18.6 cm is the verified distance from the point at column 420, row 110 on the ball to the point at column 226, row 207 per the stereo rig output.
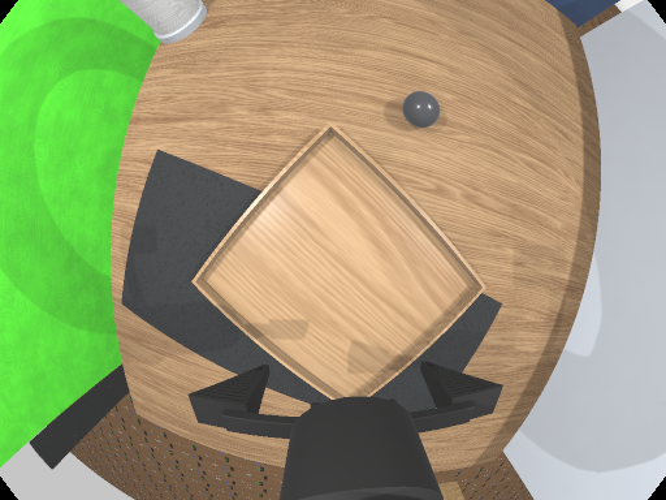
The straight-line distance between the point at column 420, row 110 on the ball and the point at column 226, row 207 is 18.6 cm.
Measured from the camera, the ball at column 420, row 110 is 17 cm away.
